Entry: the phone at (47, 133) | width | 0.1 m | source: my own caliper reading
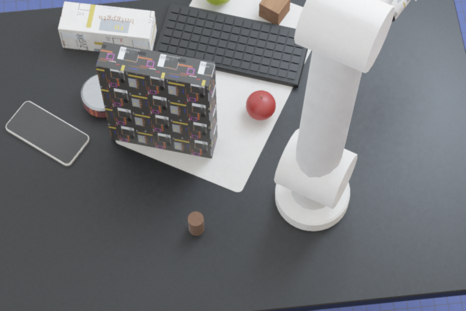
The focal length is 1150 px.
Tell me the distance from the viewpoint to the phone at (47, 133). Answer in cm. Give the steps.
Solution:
Actual size ≈ 10.0 cm, as given
Edges: (38, 149), (56, 117)
Apparent size = sqrt((56 - 38)^2 + (149 - 117)^2) = 37 px
Distance from the camera = focal length * actual size / apparent size = 1150 * 10.0 / 37 = 310.8 cm
